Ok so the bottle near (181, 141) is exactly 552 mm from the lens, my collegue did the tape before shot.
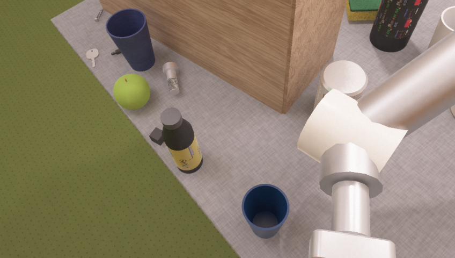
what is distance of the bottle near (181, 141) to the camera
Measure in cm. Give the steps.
Distance from the camera = 55.2 cm (given)
No estimate is needed, so the answer is 55.2 cm.
